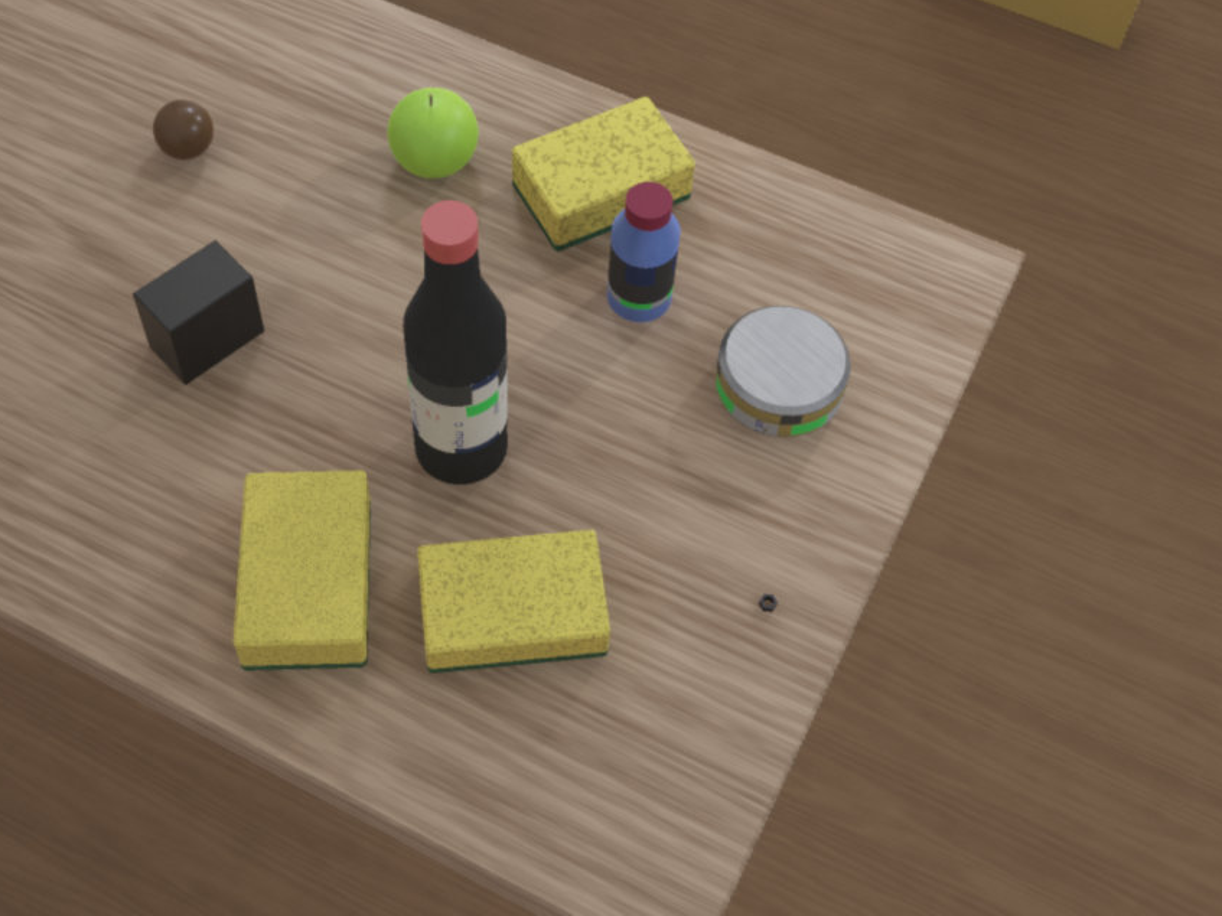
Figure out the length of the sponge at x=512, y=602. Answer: 10.7 cm
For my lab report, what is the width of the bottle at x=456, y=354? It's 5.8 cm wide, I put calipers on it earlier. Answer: 5.8 cm
